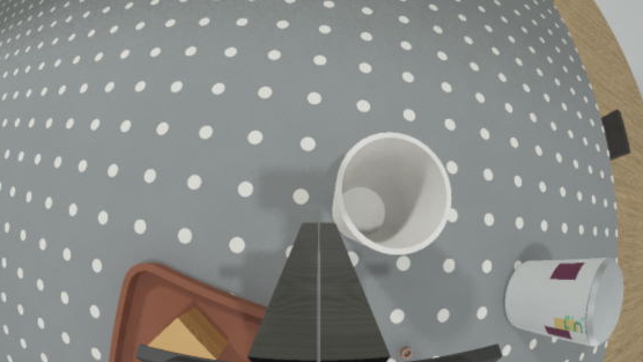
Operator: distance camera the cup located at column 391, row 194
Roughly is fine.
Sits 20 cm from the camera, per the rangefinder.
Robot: 20 cm.
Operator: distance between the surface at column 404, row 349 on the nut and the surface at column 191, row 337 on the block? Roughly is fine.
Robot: 16 cm.
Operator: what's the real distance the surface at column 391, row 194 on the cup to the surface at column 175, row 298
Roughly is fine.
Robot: 19 cm.
